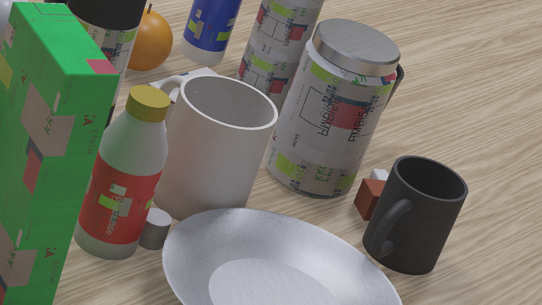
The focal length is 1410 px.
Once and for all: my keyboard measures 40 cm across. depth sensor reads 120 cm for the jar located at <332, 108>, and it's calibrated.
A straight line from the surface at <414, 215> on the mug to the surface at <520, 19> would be 69 cm long.
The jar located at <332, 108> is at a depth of 120 cm.
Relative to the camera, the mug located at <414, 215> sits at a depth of 117 cm.
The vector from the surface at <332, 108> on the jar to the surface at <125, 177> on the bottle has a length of 23 cm.
